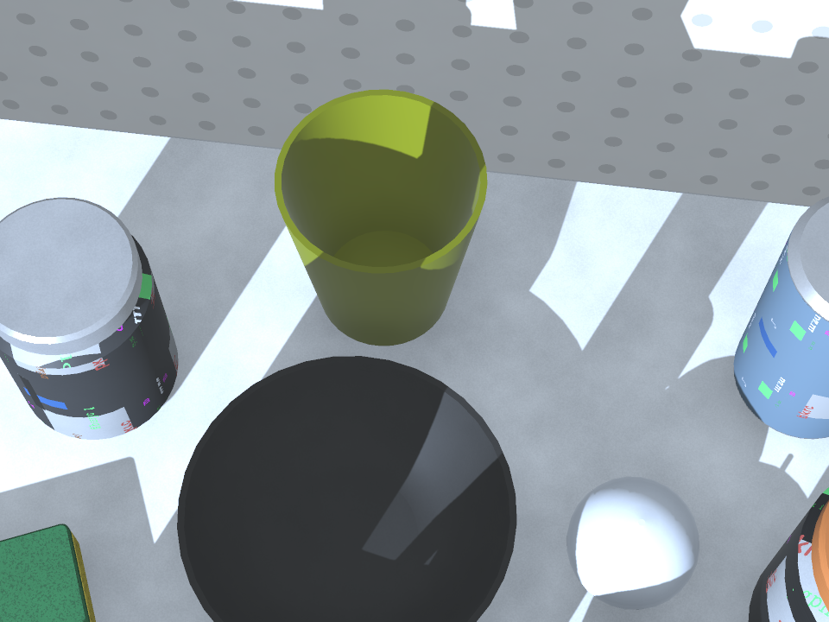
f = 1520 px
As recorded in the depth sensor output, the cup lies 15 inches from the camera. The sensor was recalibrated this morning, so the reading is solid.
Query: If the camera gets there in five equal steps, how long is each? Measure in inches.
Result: 3
